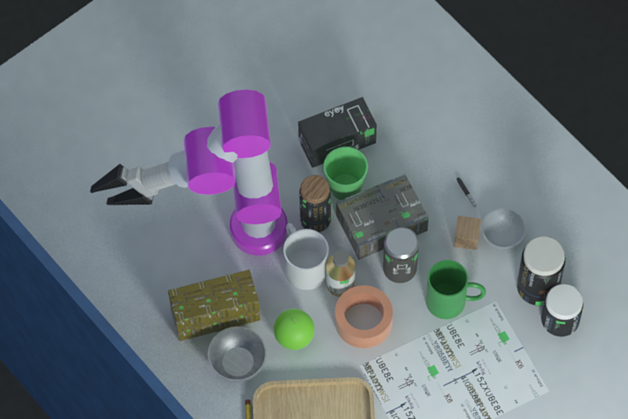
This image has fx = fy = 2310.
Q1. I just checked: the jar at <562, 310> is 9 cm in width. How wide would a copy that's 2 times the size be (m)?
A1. 0.18 m

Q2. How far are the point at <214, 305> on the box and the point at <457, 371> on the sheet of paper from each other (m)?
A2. 0.6 m

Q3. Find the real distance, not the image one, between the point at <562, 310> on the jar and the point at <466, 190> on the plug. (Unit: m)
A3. 0.44 m

